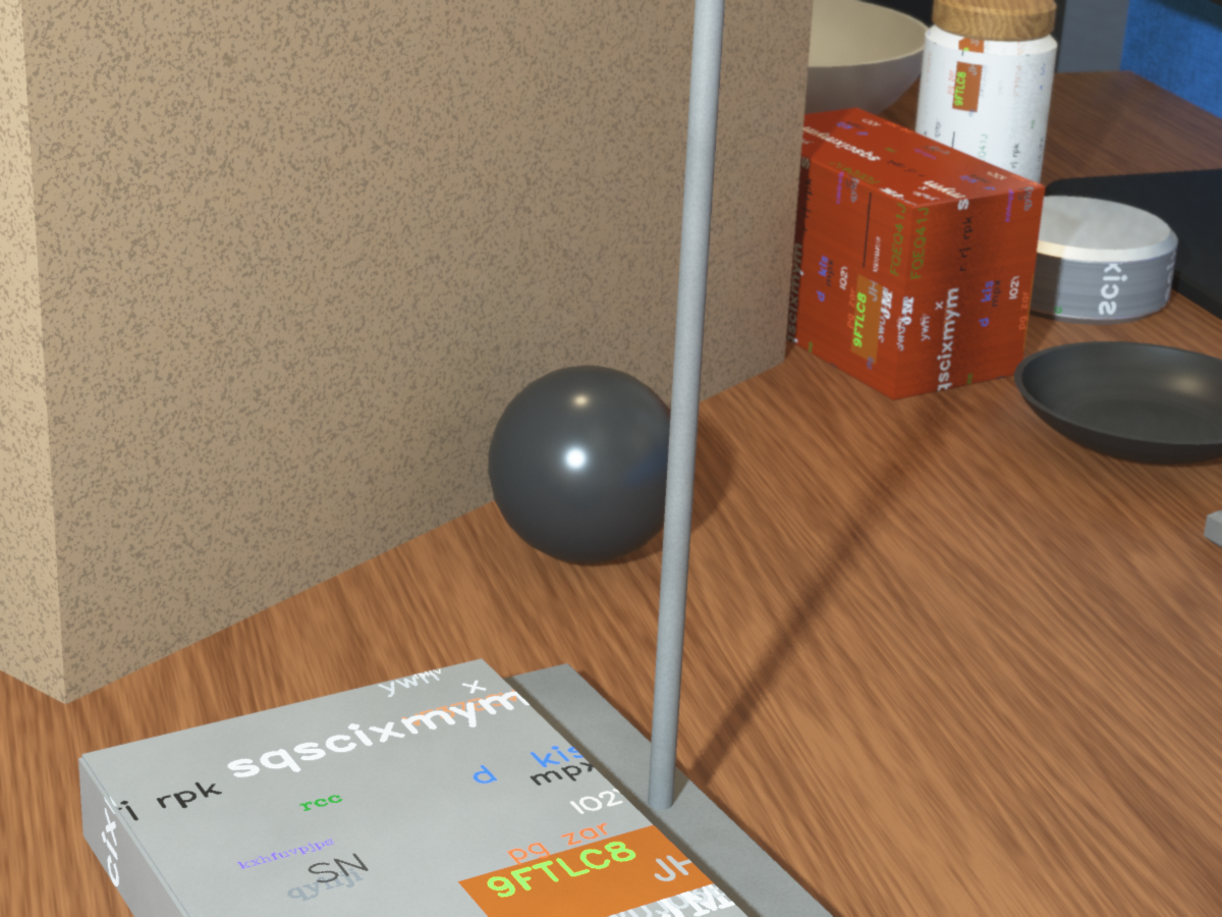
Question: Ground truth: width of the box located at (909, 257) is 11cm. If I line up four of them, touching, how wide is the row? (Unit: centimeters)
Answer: 44cm

